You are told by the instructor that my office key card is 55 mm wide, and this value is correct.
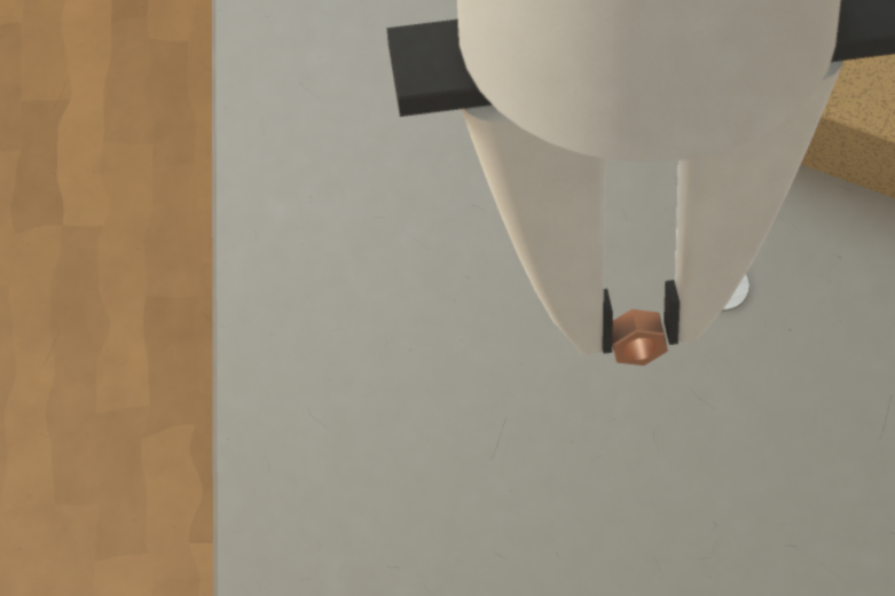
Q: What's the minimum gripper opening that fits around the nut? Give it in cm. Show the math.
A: Depth: about 56.3 cm
Edges: (613, 337), (665, 337)
Size in pixels = 665 - 613 = 52 px
Focal length: about 2350 px
Actual size = depth * size in pixels / focal length = 56.3 * 52 / 2350 = 1.2 cm
